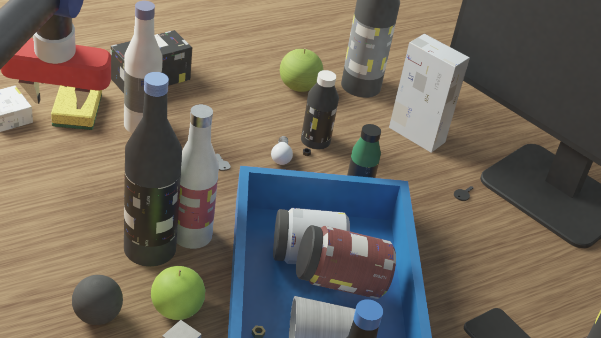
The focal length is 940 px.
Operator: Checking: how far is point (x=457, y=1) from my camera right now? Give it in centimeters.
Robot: 207.3
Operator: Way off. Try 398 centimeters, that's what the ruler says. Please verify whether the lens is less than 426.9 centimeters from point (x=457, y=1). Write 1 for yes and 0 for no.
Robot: 1
